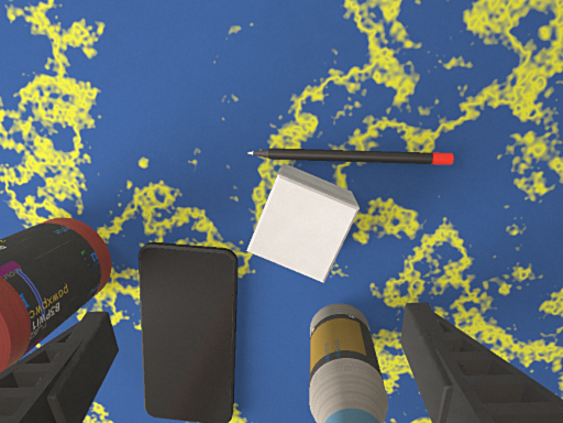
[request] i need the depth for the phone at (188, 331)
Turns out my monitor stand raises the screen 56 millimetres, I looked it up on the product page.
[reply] 283 millimetres
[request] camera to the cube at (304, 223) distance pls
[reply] 214 millimetres
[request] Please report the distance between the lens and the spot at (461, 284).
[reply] 267 millimetres
